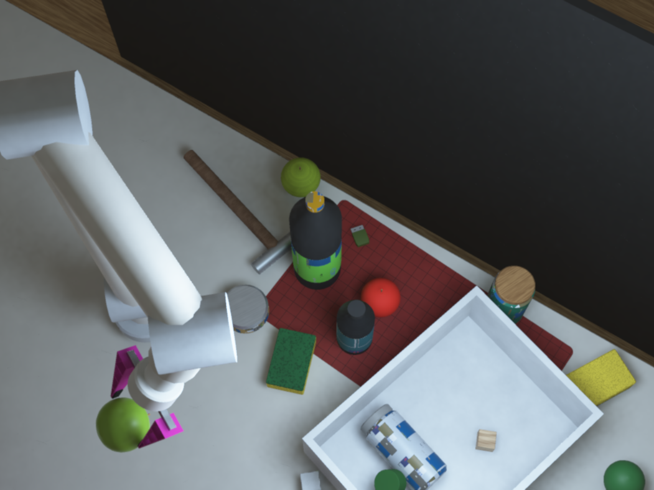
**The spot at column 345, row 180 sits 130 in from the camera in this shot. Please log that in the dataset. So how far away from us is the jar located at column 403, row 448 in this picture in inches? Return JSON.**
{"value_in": 84}

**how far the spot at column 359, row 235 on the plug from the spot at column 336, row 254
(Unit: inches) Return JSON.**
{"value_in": 8}

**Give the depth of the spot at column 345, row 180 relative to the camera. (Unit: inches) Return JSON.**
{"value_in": 130}

